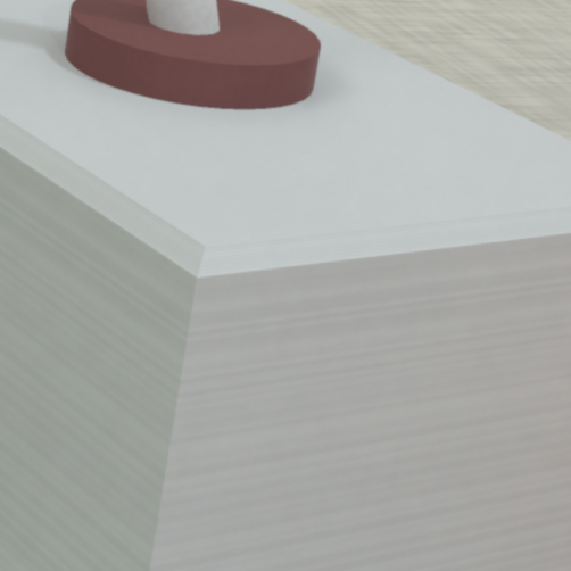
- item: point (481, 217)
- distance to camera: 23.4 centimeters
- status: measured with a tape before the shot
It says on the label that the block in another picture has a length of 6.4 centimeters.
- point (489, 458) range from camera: 24.6 centimeters.
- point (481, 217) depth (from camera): 23.4 centimeters.
